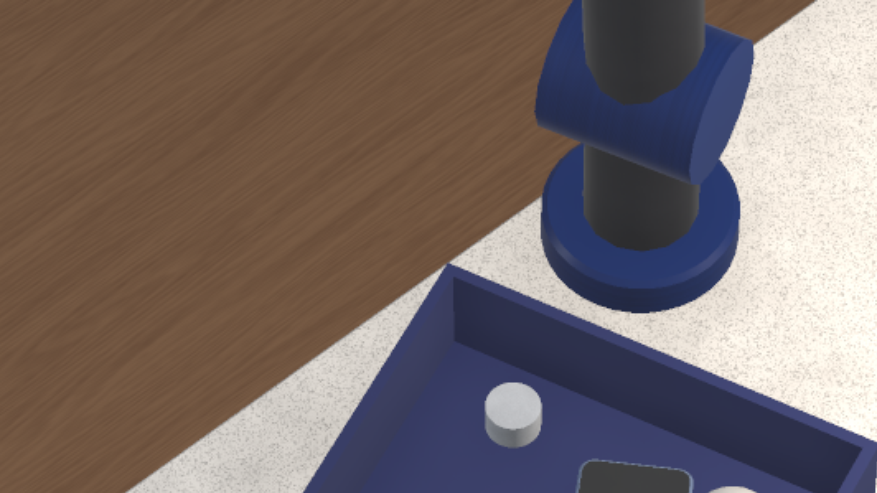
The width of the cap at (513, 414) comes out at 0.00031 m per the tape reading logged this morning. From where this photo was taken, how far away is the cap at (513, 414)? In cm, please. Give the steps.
0.00031 m can't be right, so I'll go by the picture.
Real size ≈ 3.4 cm
Endpoints: (485, 415), (539, 415)
Apparent size = 539 − 485 = 54 px
Focal length ≈ 5570 px
Distance from the camera = focal length × real size / apparent size = 5570 × 3.4 / 54 = 350.7 cm
